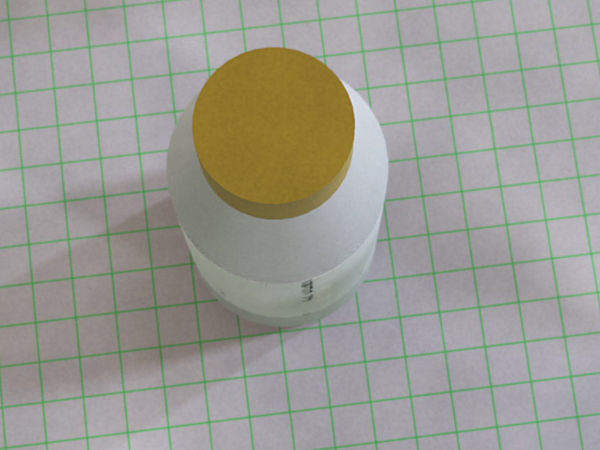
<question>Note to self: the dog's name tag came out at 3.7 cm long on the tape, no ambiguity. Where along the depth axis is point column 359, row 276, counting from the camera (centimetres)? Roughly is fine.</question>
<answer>36 cm</answer>
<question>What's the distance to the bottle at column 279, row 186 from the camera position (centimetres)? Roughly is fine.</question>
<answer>28 cm</answer>
